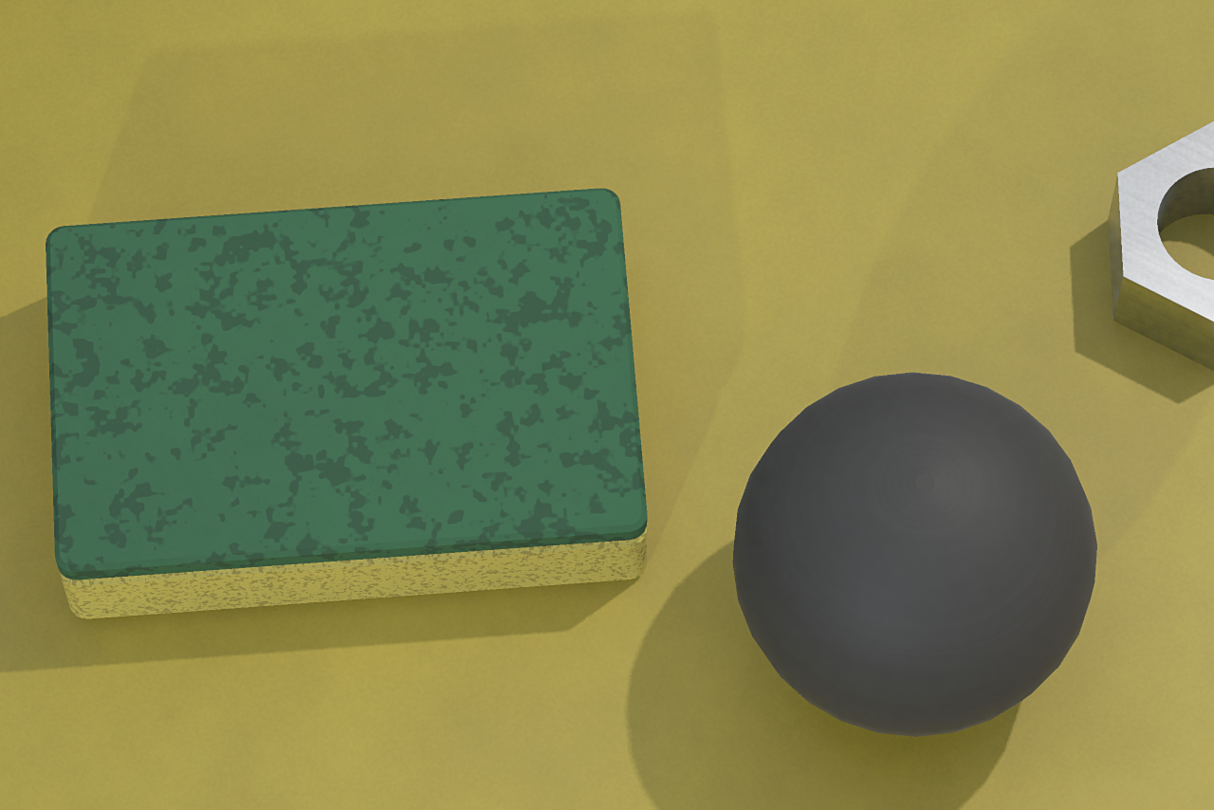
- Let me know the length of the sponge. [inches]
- 4.3 inches.
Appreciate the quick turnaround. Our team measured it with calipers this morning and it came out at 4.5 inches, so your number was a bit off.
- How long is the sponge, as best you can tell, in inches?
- 4.5 inches.
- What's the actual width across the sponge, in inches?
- 3.1 inches.
